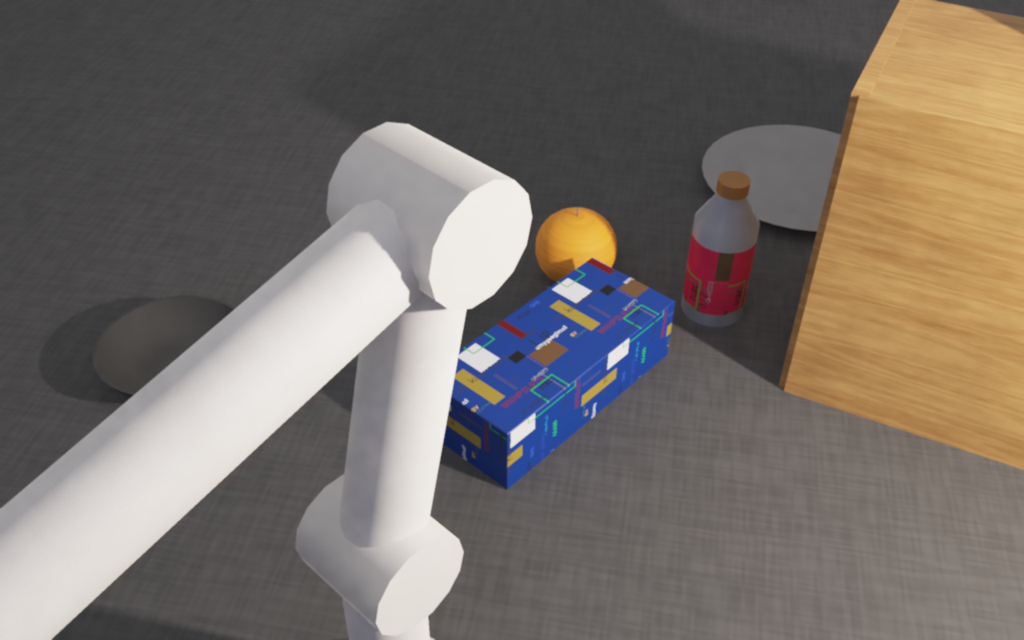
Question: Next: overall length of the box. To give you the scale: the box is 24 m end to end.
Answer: That 24 m doesn't fit this picture. I'd estimate 24 centimetres.

